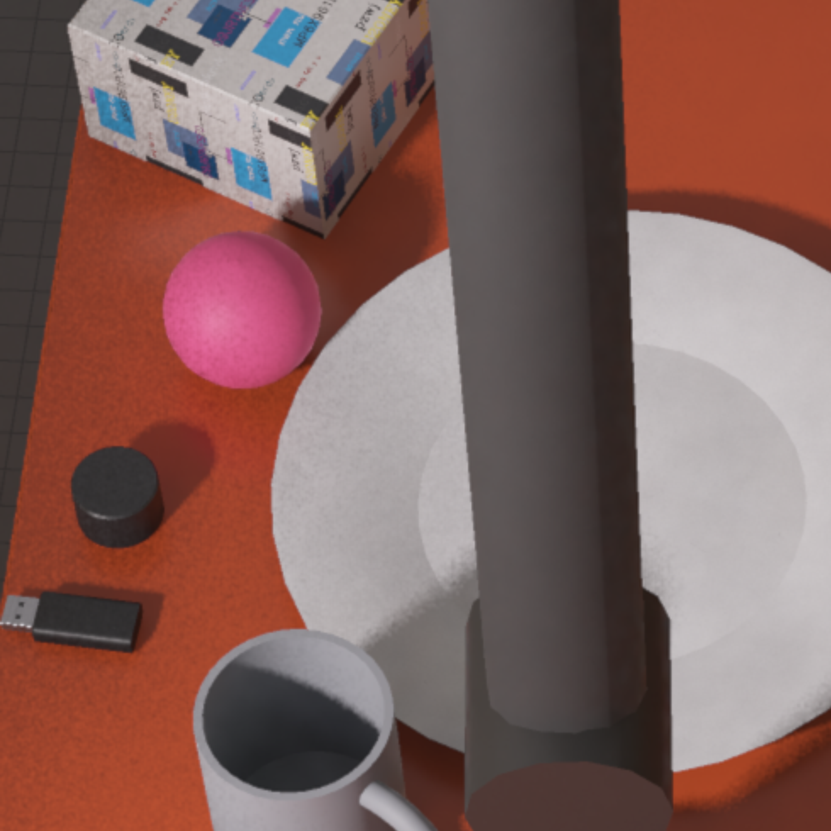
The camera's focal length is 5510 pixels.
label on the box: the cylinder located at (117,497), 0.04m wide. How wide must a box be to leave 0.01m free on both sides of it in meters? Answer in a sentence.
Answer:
Going by the figure you gave, it's 0.06m.
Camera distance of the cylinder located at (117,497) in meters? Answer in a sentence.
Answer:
The cylinder located at (117,497) has a depth from the camera of 2.57m.
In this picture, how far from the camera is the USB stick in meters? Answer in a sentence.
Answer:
The distance from the camera to the USB stick is 2.55m.
